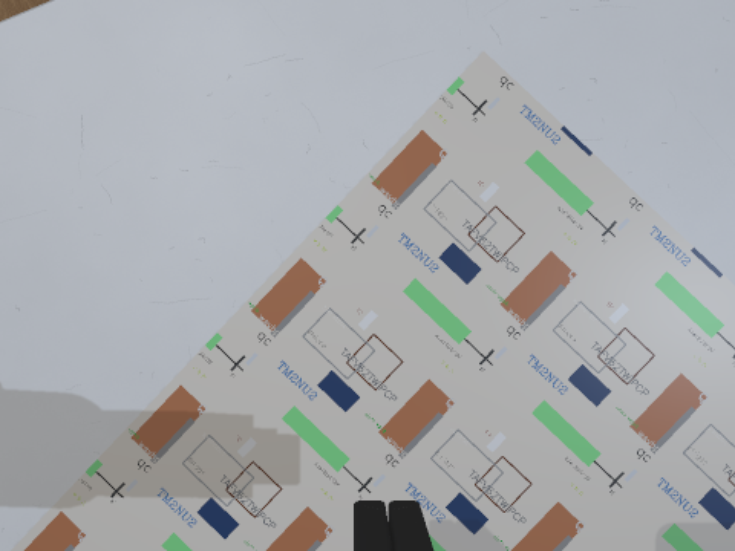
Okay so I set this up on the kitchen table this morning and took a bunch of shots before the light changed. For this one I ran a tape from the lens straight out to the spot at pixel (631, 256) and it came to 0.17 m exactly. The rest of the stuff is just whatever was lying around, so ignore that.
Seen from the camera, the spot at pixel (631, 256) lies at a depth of 0.17 m.
